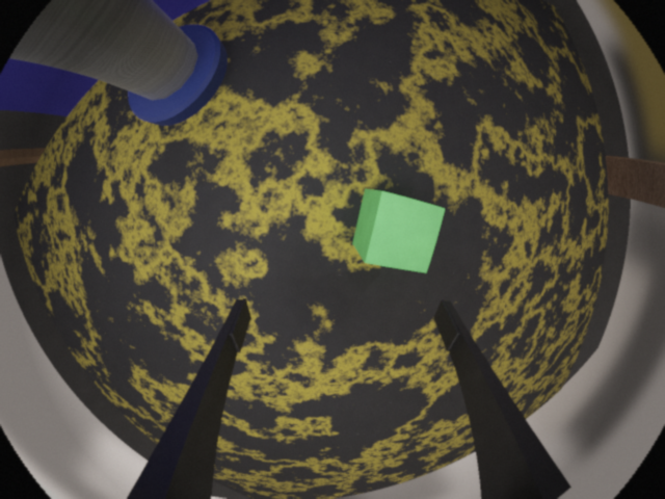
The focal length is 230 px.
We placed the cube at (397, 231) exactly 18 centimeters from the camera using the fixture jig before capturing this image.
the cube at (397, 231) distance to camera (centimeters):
18
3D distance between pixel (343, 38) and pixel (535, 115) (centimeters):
29
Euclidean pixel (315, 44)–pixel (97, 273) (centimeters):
42
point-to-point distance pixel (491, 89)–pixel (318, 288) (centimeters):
33
